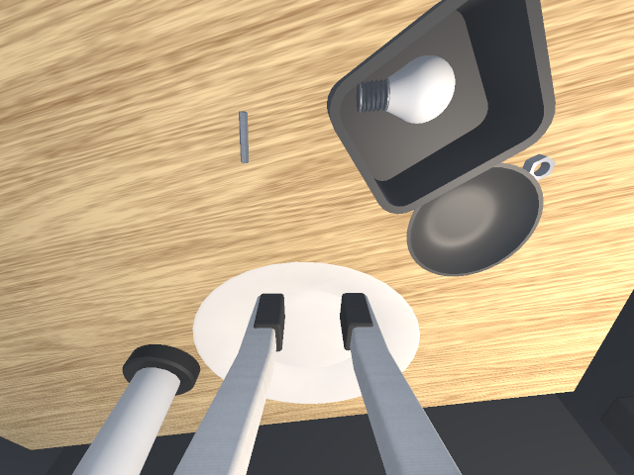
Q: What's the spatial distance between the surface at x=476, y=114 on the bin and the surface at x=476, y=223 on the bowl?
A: Roughly 8.9 cm
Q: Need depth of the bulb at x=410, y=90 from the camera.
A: Roughly 13.4 cm
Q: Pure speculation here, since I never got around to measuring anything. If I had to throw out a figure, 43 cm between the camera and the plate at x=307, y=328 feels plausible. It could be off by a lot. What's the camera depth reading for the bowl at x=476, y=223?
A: Roughly 21.1 cm
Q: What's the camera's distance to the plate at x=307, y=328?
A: Roughly 28.5 cm
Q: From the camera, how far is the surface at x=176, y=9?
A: Roughly 14.2 cm
